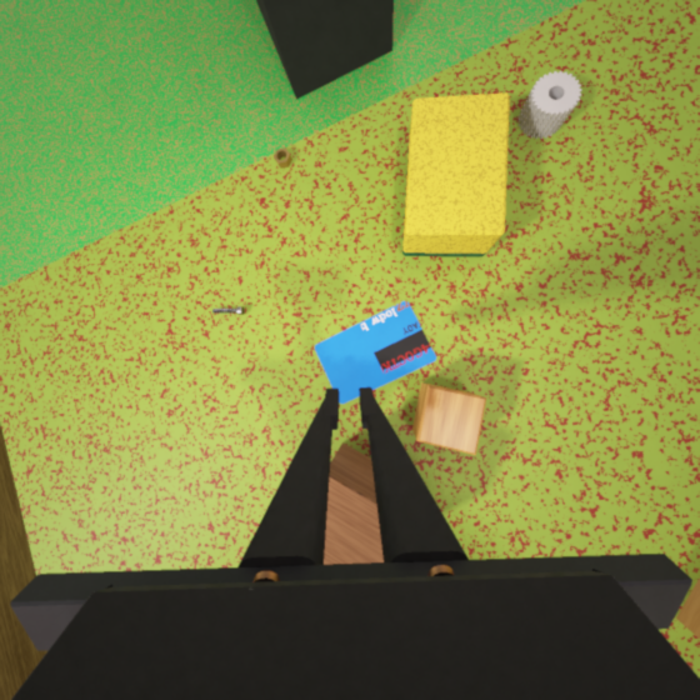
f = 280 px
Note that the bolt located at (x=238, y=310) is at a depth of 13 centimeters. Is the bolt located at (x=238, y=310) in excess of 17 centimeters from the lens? no
